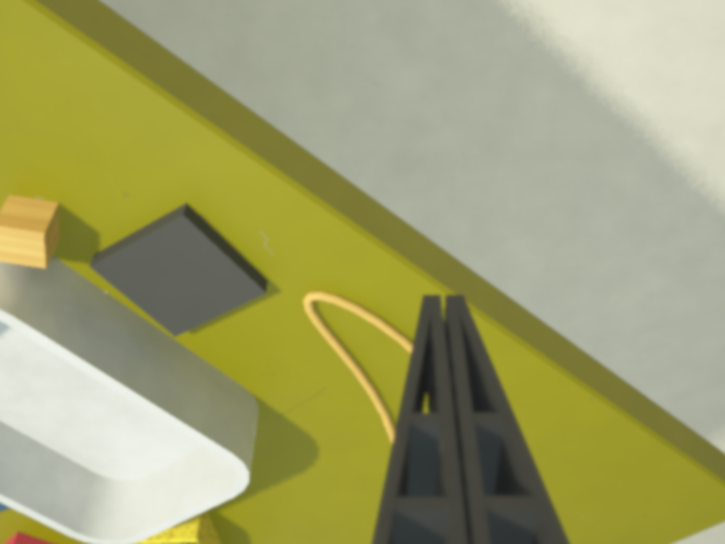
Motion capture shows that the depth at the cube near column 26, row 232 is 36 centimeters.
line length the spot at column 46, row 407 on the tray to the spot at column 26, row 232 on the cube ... 14.9 centimeters
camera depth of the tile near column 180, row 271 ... 39.1 centimeters
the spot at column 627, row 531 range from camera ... 55.8 centimeters
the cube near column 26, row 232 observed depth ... 36 centimeters
